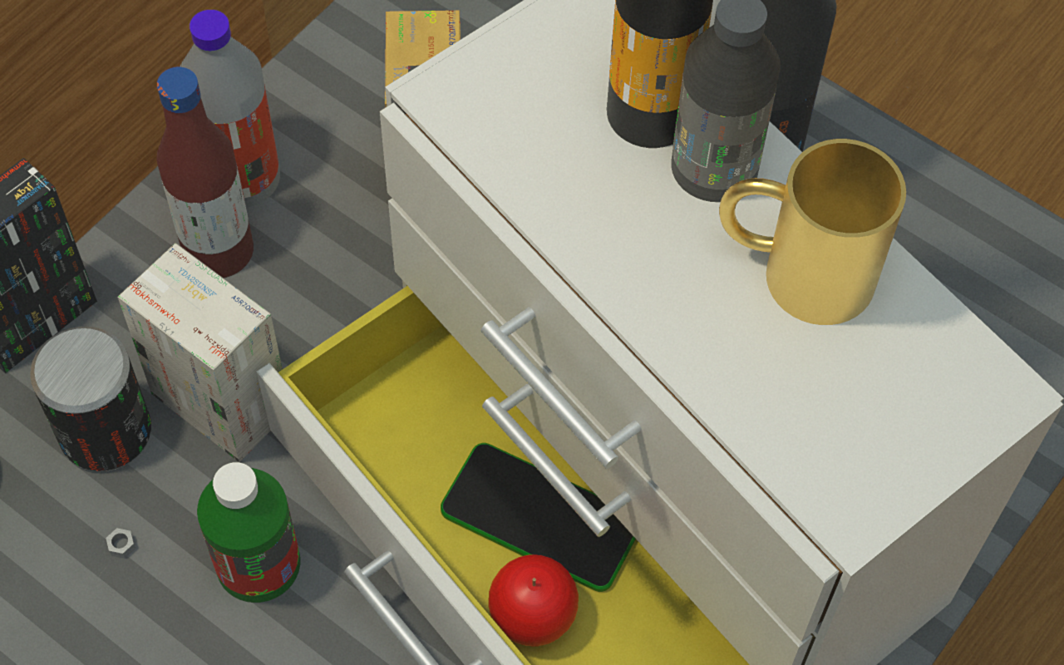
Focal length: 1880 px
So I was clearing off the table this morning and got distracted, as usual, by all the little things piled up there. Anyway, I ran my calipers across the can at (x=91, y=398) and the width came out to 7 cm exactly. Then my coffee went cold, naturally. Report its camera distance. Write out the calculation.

Physical size ≈ 7.0 cm, as given
Edges: (46, 417), (137, 380)
Apparent size = sqrt((137 - 46)^2 + (417 - 380)^2) = 98 px
Distance from the camera = focal length * physical size / apparent size = 1880 * 7.0 / 98 = 134.3 cm
